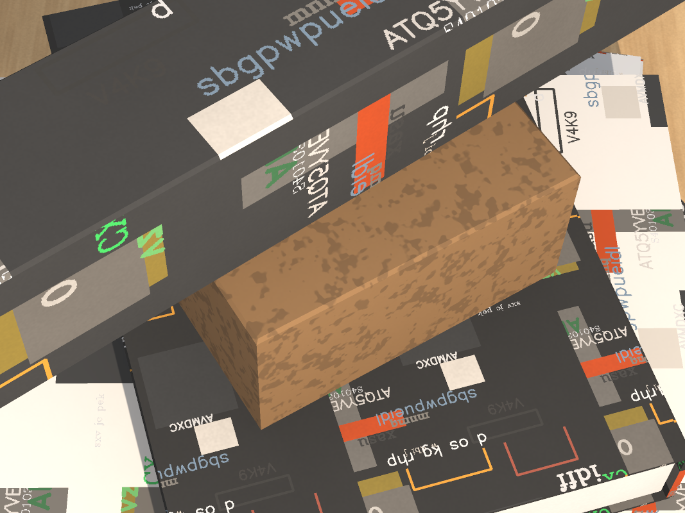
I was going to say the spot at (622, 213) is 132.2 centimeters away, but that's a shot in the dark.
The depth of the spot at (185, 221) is 28.4 centimeters.
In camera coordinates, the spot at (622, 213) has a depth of 40 centimeters.
